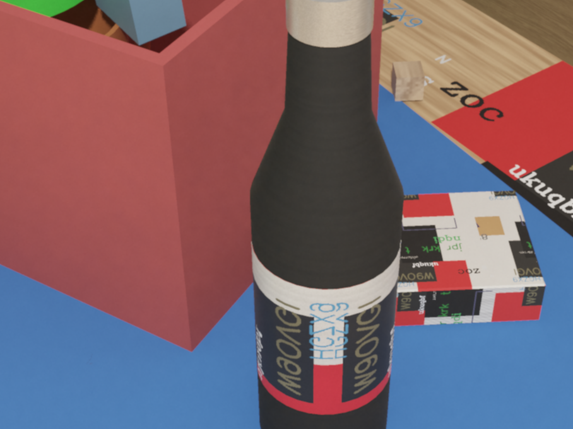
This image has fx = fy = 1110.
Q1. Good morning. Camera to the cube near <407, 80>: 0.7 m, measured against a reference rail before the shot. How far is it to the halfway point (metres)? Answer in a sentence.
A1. Going by the figure you gave, it's 0.35 m.

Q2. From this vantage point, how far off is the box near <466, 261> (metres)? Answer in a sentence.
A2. The camera sees the box near <466, 261> at a depth of 0.56 m.

